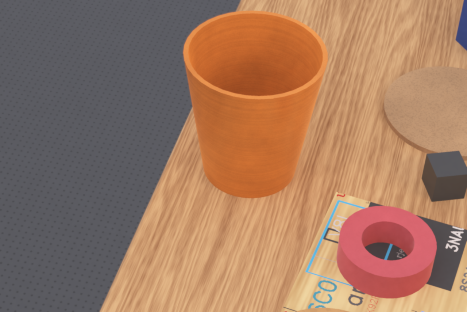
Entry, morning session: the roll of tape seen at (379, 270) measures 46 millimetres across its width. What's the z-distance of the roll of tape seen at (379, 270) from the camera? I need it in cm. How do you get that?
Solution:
Real size = 4.6 cm (from the question)
Endpoints: (338, 241), (433, 262)
Apparent size = √((433 − 338)² + (262 − 241)²) = 97 px
Focal length ≈ 1080 px
Depth = focal length × real size / apparent size = 1080 × 4.6 / 97 = 51.2 cm
